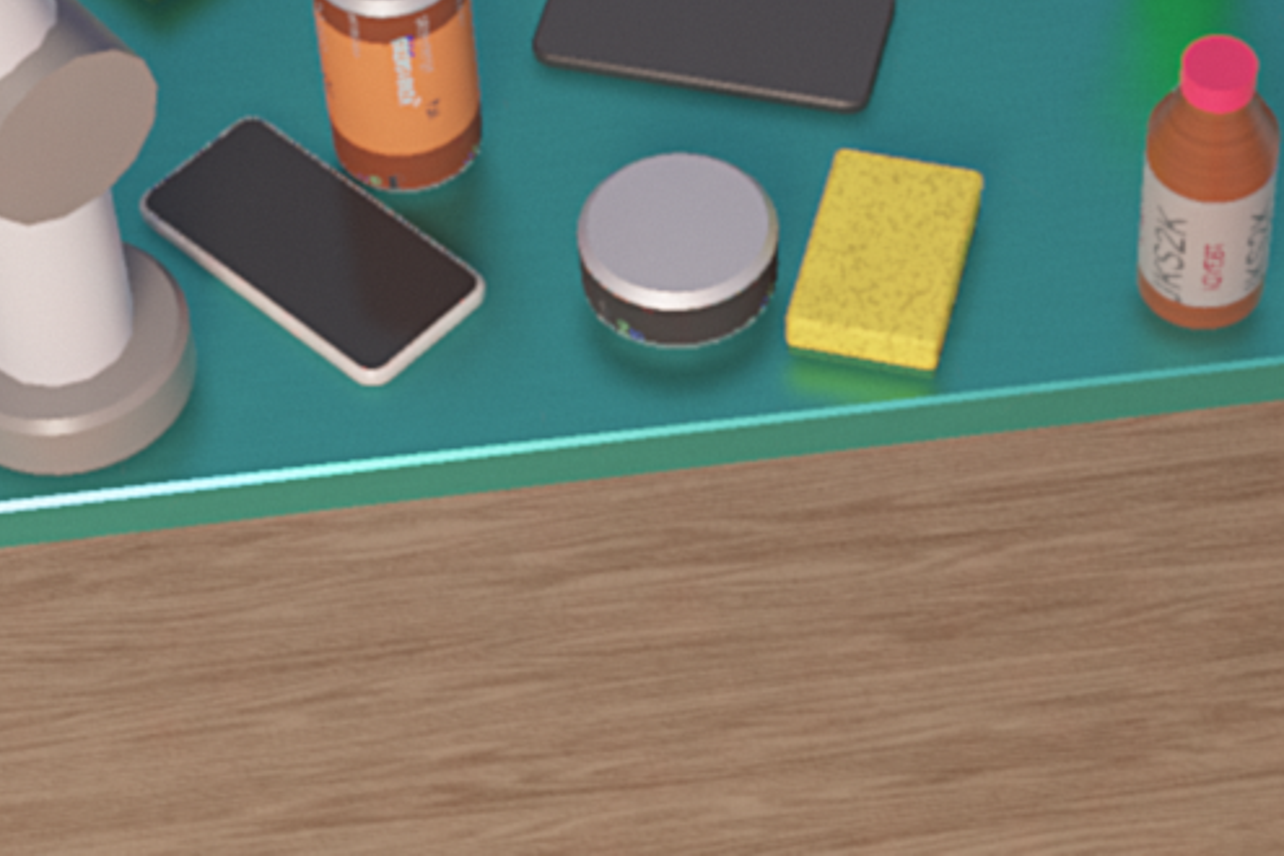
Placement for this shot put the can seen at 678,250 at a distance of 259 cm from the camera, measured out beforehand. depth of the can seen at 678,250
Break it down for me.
Distance ≈ 259.0 cm (as stated)
Answer: 259.0 cm
